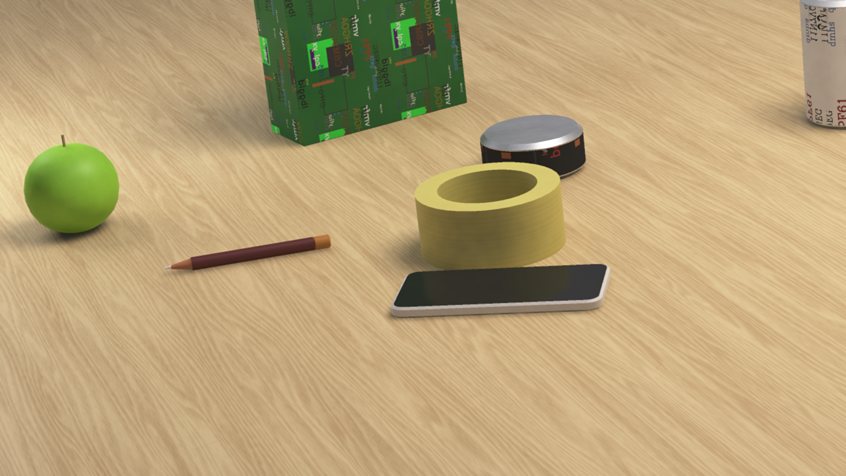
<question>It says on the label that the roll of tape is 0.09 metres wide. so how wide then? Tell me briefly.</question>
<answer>0.09 metres</answer>
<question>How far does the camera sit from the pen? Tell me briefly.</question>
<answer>1.52 metres from the camera.</answer>
